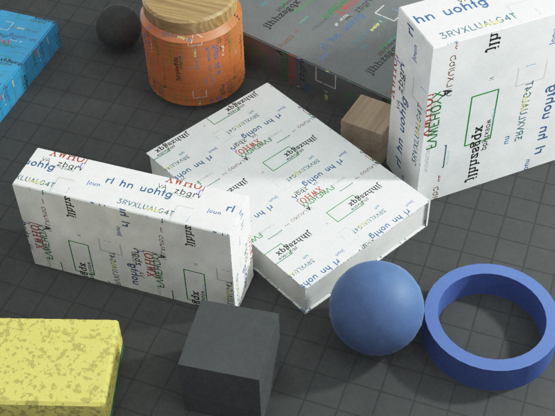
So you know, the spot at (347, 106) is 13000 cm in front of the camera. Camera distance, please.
About 93 cm, going by the photo. Is 13000 cm a typo?
